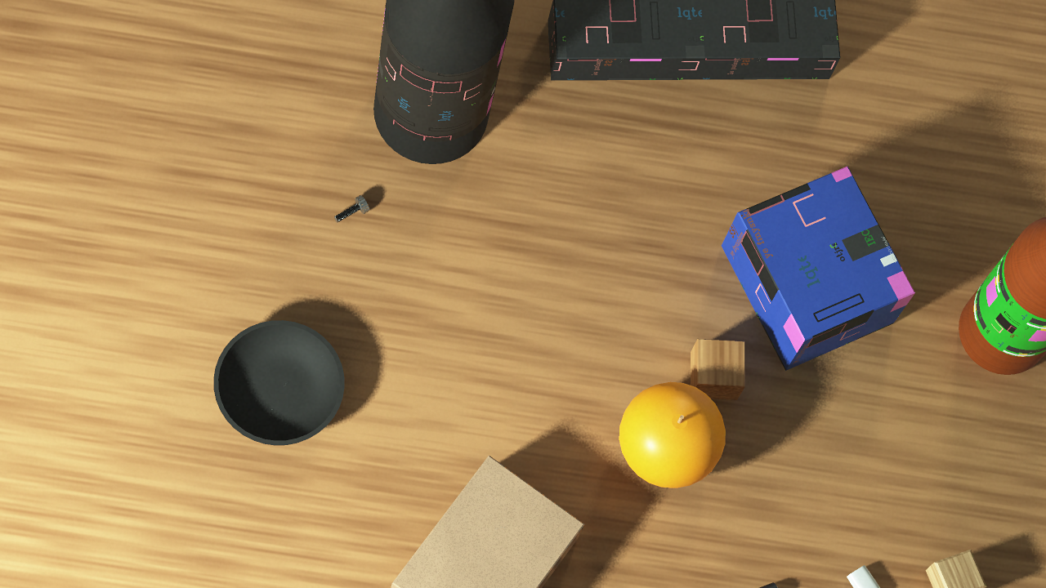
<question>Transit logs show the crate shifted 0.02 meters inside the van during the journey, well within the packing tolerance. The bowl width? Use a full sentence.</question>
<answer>The bowl measures 0.08 meters across.</answer>
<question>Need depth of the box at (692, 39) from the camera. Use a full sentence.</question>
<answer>Seen from the camera, the box at (692, 39) lies at a depth of 1.83 meters.</answer>
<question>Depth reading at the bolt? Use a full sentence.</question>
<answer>The bolt is at a depth of 1.81 meters.</answer>
